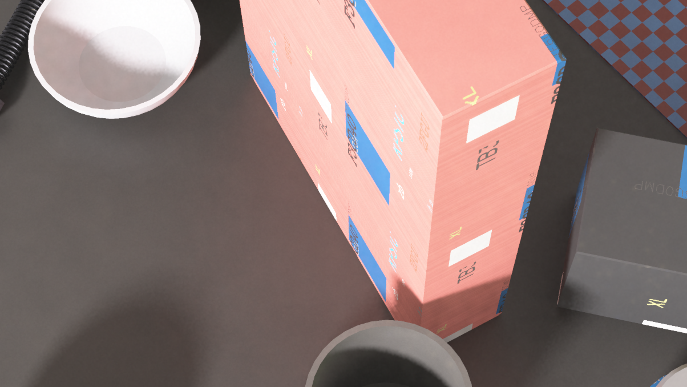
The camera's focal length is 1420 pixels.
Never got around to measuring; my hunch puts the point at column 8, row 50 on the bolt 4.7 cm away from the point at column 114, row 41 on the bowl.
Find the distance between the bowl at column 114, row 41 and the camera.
83.2 cm
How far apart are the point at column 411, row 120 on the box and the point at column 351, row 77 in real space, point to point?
6.6 cm
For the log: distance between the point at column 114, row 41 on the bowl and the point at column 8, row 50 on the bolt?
6.1 cm
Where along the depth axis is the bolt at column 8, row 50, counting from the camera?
81.4 cm
